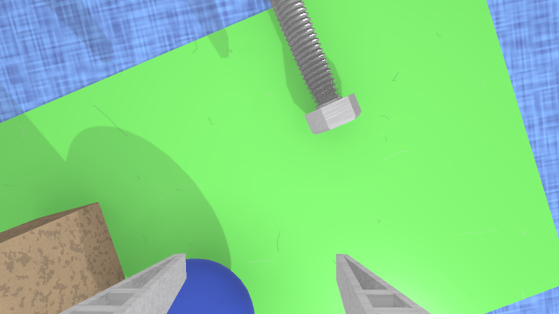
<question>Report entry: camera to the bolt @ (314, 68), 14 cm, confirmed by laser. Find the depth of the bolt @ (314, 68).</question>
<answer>14 cm</answer>
